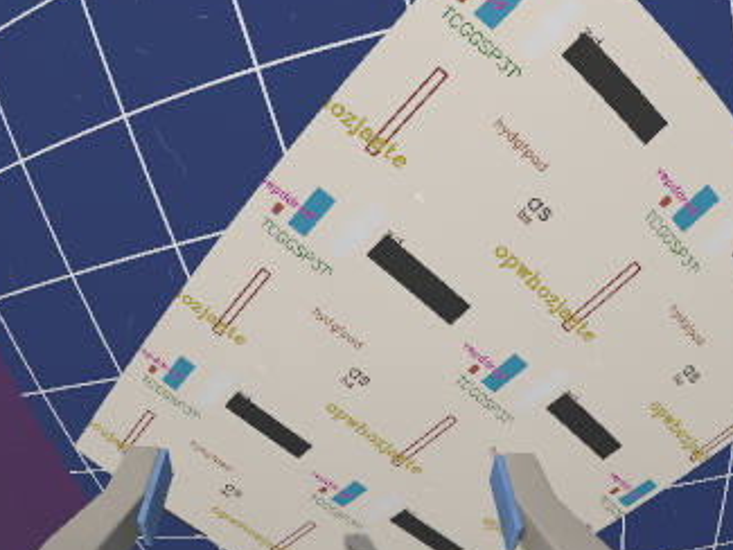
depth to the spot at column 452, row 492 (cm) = 24.9
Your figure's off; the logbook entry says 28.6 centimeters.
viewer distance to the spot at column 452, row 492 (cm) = 28.6
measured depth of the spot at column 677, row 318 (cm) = 23.2
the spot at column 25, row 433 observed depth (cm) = 140.7
